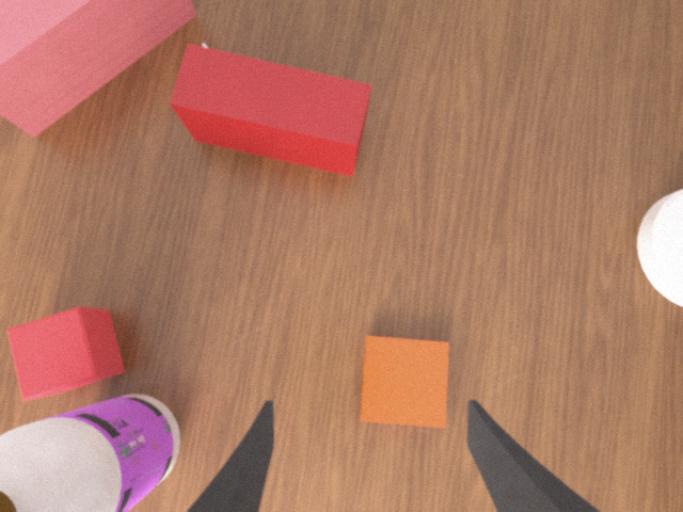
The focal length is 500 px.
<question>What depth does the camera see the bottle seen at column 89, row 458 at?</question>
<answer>approximately 8.9 inches</answer>
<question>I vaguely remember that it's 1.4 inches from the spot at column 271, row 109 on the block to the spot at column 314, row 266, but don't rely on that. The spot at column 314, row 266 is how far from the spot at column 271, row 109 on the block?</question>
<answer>approximately 4.4 inches</answer>
